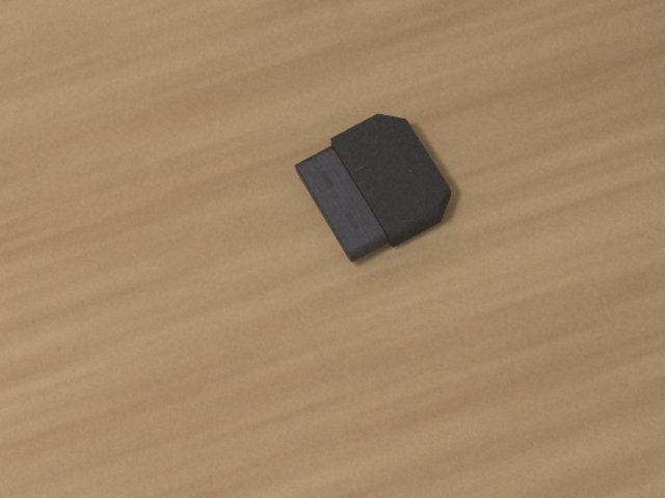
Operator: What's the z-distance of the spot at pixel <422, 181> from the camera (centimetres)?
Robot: Around 47.5 cm
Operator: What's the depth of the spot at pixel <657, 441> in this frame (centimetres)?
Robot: Around 45.3 cm
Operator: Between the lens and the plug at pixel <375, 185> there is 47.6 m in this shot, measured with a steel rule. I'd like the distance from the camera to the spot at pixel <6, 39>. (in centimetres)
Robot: Around 51.2 cm
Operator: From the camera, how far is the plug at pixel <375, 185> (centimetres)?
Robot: Roughly 47.6 cm. The 47.6 m figure must have the wrong number or unit.
